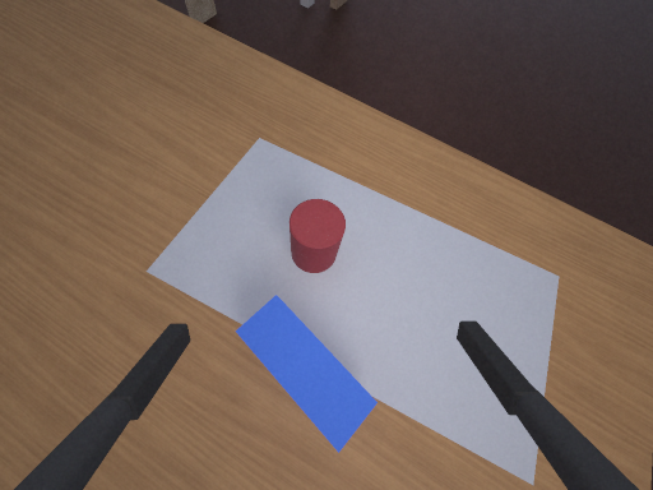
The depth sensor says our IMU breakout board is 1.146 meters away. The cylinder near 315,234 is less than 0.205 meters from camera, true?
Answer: No.
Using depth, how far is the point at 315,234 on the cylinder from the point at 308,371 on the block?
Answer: Around 0.114 meters.
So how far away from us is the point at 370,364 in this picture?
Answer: Around 0.272 meters.
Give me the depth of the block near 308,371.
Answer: Around 0.218 meters.
